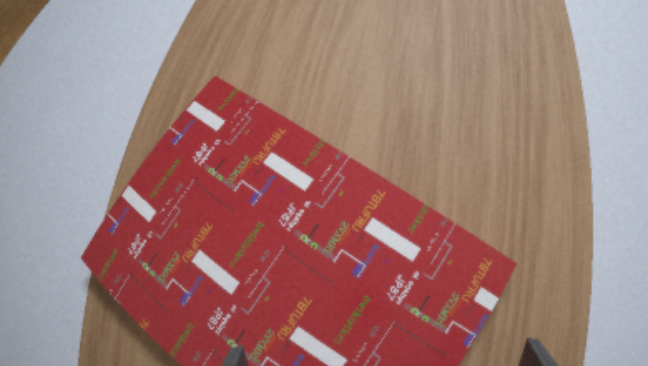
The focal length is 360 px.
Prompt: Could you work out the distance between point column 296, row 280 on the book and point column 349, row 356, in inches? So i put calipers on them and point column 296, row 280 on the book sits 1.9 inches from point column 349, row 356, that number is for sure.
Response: 1.9

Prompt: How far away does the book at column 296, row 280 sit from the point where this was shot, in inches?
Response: 7.3

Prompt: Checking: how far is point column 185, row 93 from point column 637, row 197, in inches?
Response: 13.2

